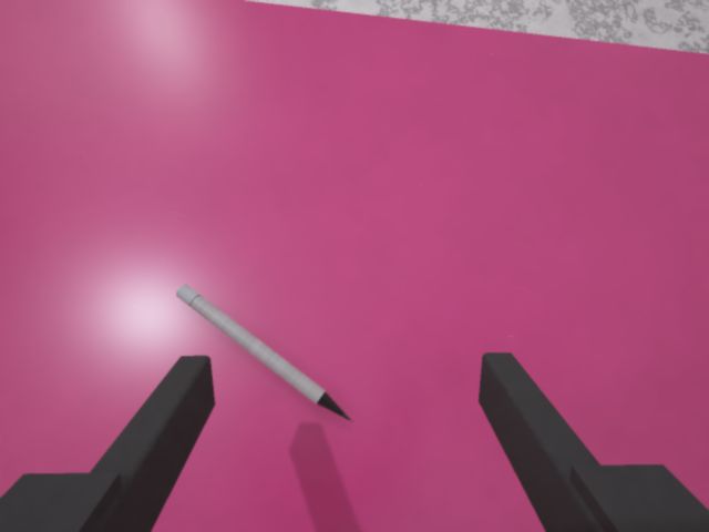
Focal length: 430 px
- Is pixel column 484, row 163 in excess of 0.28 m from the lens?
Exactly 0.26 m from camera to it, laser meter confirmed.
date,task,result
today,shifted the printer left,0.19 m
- No.
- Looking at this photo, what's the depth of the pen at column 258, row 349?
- 0.2 m.
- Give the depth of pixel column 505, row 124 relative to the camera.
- 0.27 m.
